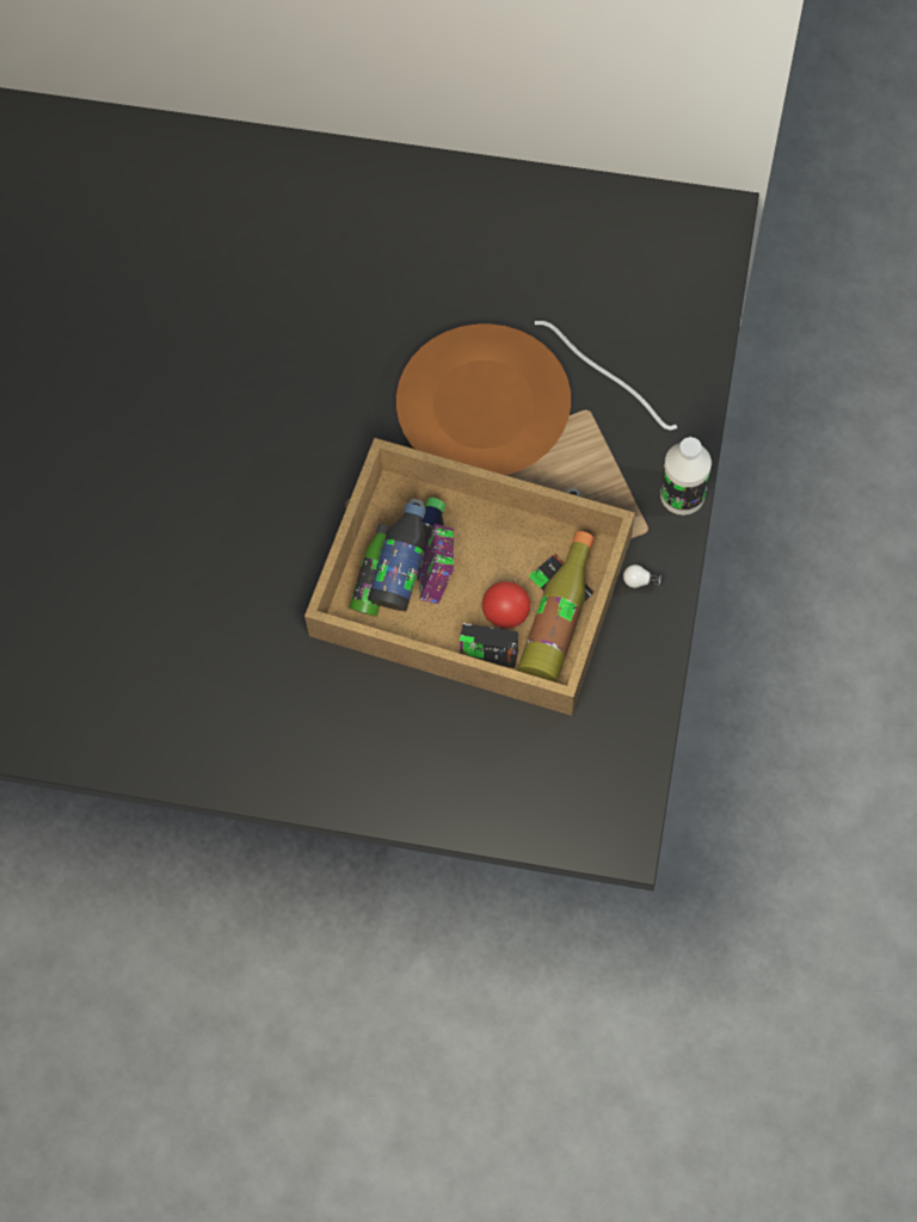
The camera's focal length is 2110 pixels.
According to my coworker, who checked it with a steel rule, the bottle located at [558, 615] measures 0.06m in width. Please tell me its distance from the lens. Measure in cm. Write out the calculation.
Real span = 6.0 cm (as stated)
Endpoints: (542, 598), (580, 612)
Span in pixels = √((580 - 542)² + (612 - 598)²) = 40 px
Distance from the camera = focal length × real span / span in pixels = 2110 × 6.0 / 40 = 316.5 cm
